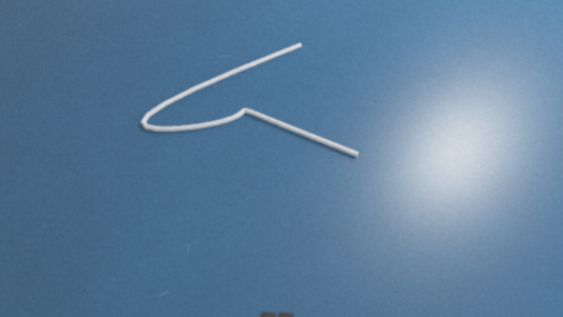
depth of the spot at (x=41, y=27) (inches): 14
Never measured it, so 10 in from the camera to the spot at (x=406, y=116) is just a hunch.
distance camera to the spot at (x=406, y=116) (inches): 11
